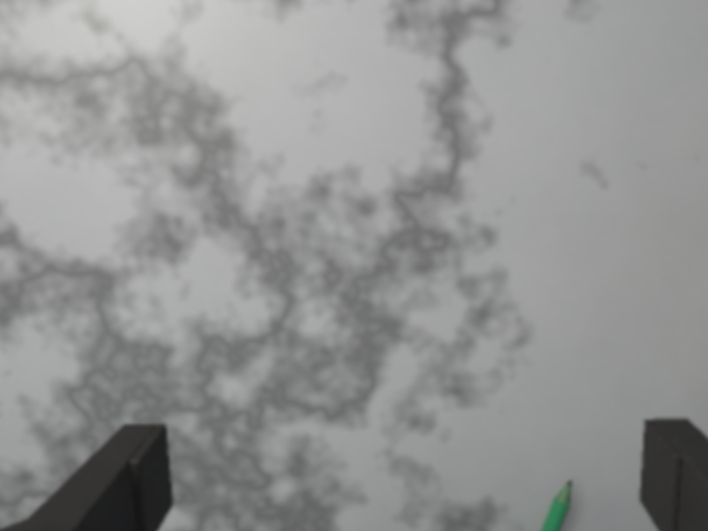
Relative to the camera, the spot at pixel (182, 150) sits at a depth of 27 cm.
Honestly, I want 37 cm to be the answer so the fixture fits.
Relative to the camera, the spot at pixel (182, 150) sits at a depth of 27 cm.
